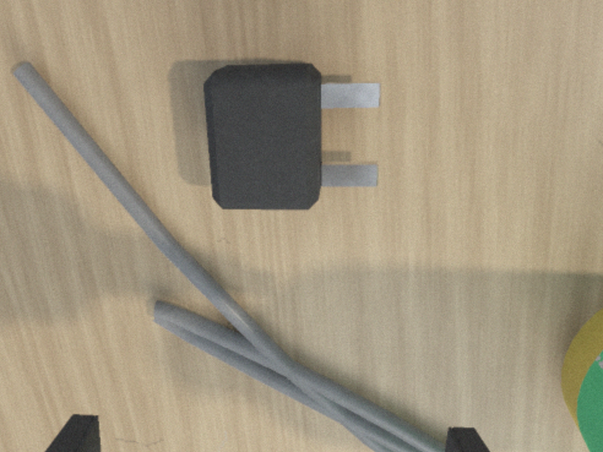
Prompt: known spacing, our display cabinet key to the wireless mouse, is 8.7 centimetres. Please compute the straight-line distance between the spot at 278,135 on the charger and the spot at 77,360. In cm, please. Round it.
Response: Approx. 12 centimetres.

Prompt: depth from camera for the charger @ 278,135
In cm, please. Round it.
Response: Approx. 15 centimetres.

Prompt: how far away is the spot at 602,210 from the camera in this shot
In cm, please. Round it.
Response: Approx. 17 centimetres.

